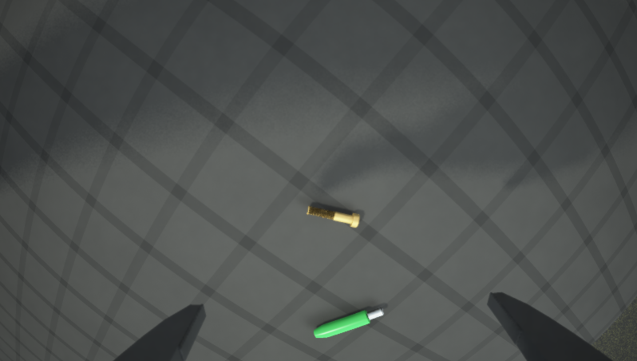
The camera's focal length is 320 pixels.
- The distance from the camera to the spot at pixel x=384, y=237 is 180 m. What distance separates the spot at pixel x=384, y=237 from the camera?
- Roughly 185 millimeters. The 180 m figure must have the wrong number or unit.
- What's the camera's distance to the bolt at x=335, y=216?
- The depth is 174 millimeters.
